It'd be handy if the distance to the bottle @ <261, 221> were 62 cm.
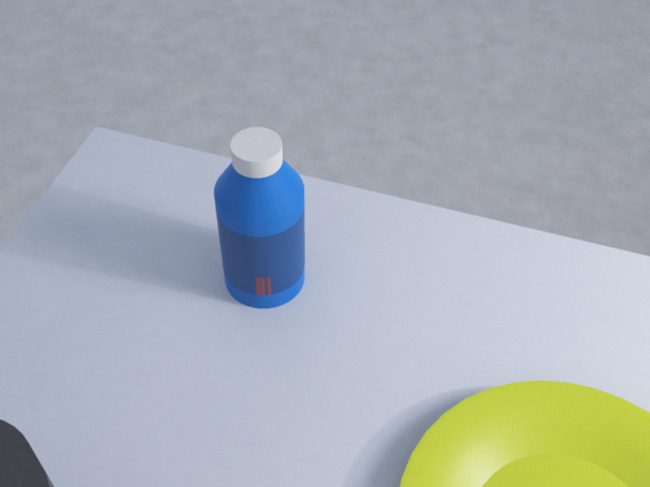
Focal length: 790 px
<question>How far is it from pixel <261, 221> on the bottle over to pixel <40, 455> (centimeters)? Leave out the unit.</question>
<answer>18.8</answer>
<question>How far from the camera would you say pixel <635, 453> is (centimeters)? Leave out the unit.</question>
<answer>46</answer>
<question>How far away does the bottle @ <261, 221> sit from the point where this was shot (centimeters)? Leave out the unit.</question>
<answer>47.1</answer>
